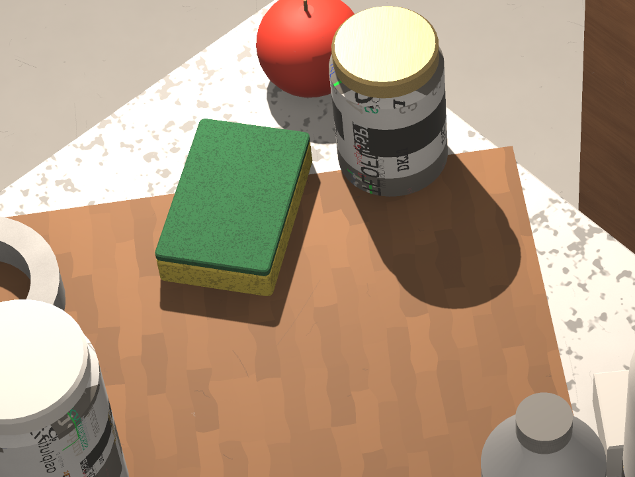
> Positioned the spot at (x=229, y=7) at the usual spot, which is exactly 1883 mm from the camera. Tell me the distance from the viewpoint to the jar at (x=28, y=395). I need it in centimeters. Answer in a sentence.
It's 88.8 centimeters away.
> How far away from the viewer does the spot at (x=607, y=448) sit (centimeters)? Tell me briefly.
Depth: 95.1 centimeters.
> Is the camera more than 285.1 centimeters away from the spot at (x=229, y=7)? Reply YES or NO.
NO.
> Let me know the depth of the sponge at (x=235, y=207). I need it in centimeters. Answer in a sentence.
It's 104.6 centimeters away.
